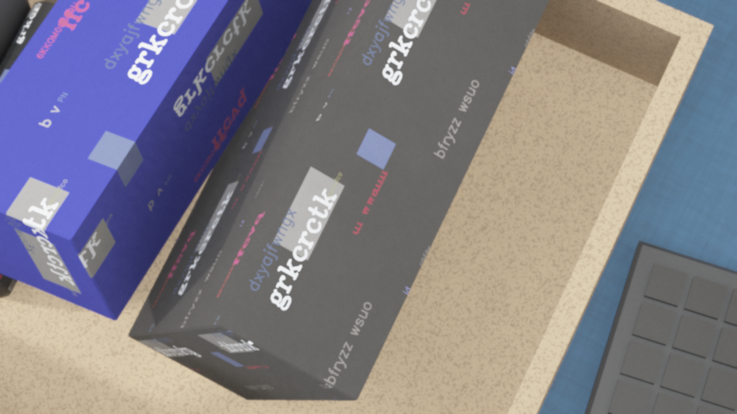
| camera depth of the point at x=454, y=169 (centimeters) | 86 |
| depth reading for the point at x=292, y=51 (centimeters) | 96 |
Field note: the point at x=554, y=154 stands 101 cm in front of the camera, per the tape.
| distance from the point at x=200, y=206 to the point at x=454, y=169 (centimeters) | 15 |
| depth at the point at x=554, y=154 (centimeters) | 101 |
